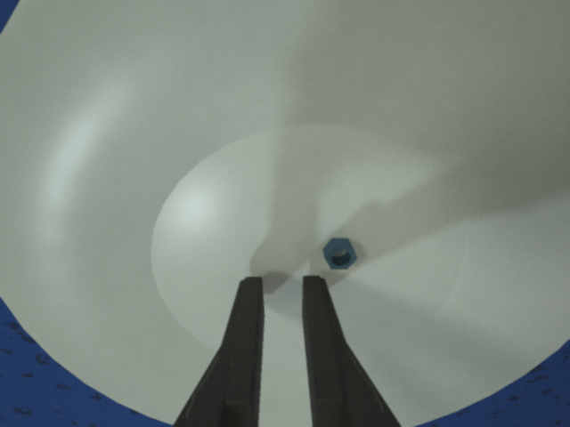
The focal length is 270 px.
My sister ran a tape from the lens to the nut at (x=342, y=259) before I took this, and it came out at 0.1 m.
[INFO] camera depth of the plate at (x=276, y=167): 0.08 m
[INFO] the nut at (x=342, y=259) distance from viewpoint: 0.1 m
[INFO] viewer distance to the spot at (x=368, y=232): 0.1 m
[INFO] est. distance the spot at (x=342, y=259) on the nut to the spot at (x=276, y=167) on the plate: 0.04 m
